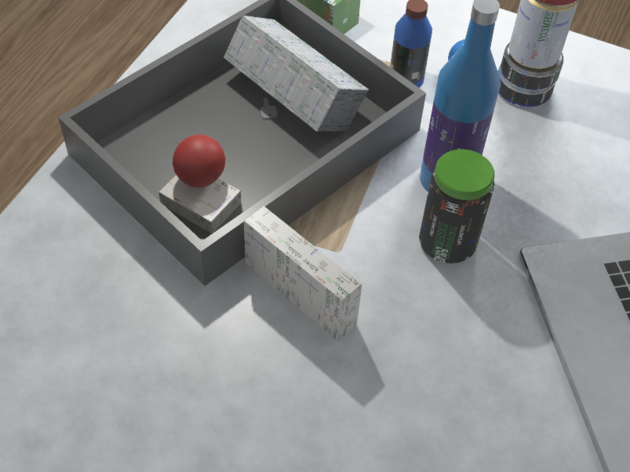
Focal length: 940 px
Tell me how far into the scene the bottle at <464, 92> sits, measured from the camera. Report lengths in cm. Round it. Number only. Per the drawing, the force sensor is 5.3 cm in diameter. 114
